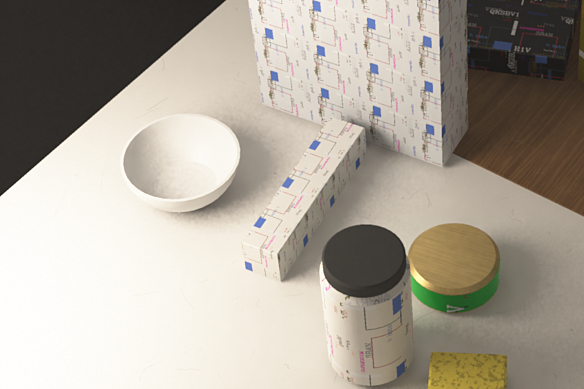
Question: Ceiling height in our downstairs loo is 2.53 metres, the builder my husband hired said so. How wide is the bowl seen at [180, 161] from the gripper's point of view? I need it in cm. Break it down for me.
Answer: Distance ≈ 160.9 cm
Edges: (120, 162), (238, 162)
Size in the image = 238 - 120 = 118 px
Focal length ≈ 1650 px
Actual size = distance · size in the image / focal length = 160.9 · 118 / 1650 = 11.5 cm
